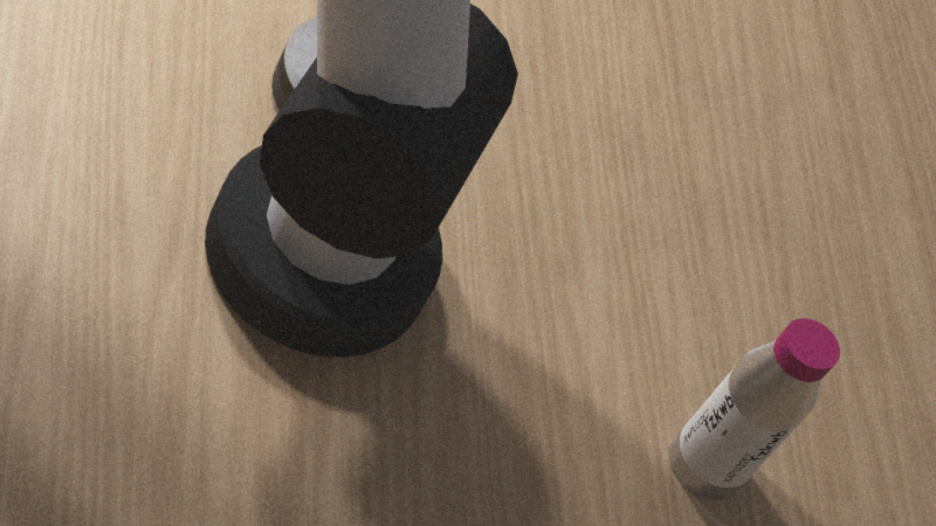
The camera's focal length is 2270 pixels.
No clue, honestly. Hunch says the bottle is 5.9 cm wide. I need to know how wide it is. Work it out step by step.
Distance: about 117.3 cm
Edges: (724, 379), (788, 436)
Size in pixels = sqrt((788 - 724)^2 + (436 - 379)^2) = 86 px
True size = distance * size in pixels / focal length = 117.3 * 86 / 2270 = 4.4 cm
